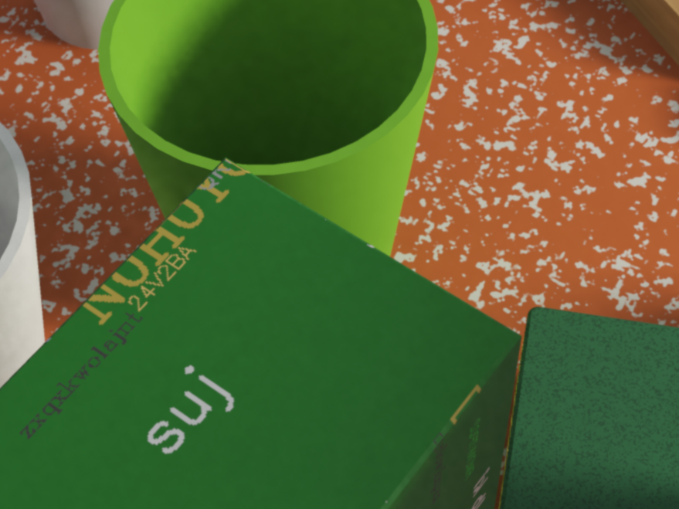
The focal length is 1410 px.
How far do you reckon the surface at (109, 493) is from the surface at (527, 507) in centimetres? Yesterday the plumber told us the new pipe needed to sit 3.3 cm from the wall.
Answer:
15.1
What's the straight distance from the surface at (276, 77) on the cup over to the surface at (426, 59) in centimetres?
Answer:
8
